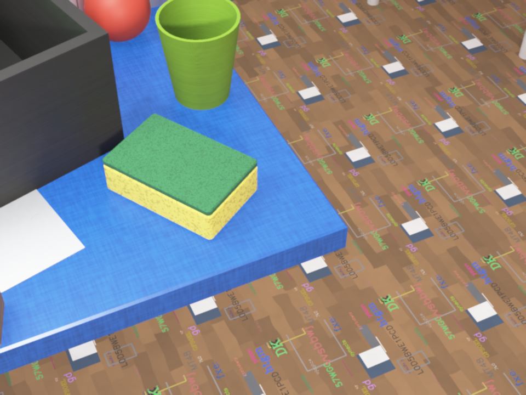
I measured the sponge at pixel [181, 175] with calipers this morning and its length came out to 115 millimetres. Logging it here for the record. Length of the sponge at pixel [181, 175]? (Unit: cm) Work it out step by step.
Actual size ≈ 11.5 cm (given)
There's nothing to calculate: the length is 11.5 cm.
